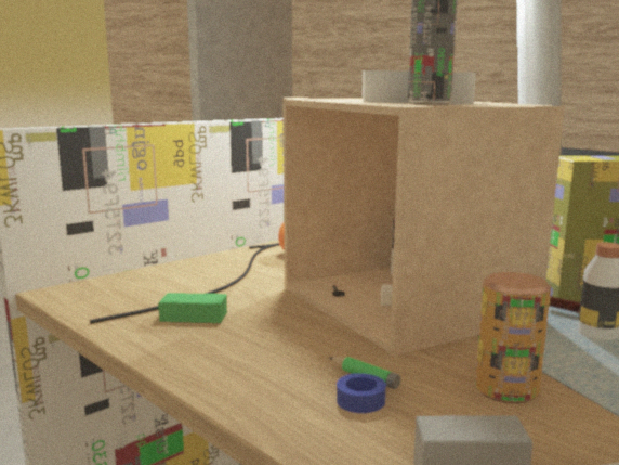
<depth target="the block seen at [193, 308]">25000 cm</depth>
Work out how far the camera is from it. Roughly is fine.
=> It looks closer to 84 cm, so I'd double-check that 25000 cm.
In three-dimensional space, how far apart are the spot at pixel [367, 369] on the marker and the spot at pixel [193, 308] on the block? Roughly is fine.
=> They're about 28 cm apart.
